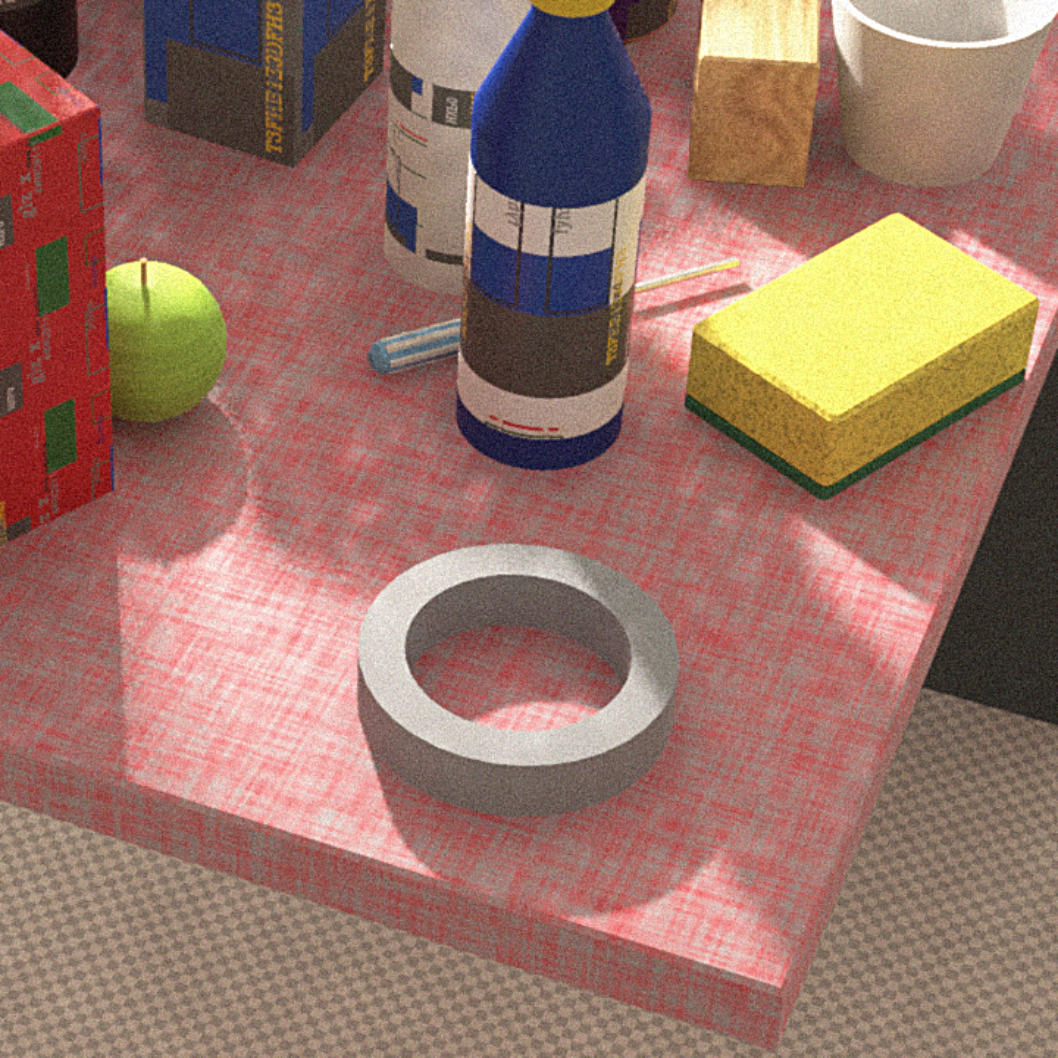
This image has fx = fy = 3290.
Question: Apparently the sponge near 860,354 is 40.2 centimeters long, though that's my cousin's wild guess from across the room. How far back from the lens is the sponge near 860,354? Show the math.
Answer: Real size ≈ 12.0 cm
Edges: (724, 434), (995, 271)
Size in pixels = √((995 - 724)² + (434 - 271)²) = 316 px
Depth = focal length × real size / size in pixels = 3290 × 12.0 / 316 = 124.9 cm
